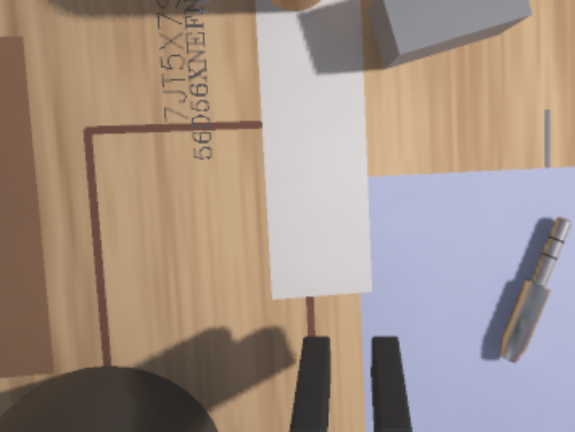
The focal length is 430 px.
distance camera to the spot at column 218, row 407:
7 inches.
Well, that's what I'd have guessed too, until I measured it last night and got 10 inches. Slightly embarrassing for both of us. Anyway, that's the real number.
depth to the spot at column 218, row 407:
10 inches.
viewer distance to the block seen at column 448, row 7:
7 inches.
